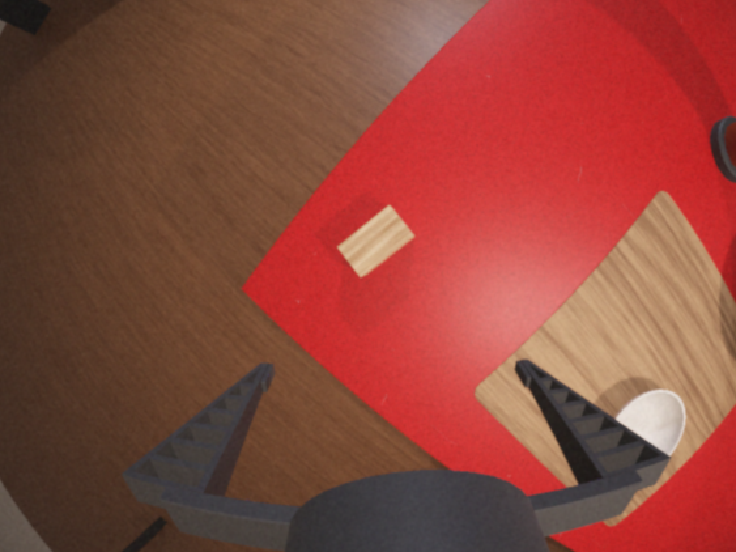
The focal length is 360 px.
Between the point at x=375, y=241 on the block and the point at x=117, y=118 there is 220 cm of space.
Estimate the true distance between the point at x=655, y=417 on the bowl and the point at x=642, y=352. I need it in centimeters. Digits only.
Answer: 13.7
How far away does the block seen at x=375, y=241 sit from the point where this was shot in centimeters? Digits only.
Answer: 49.2
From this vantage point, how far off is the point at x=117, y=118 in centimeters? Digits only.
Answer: 173.3
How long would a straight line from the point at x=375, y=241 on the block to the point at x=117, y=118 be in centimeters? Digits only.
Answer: 220
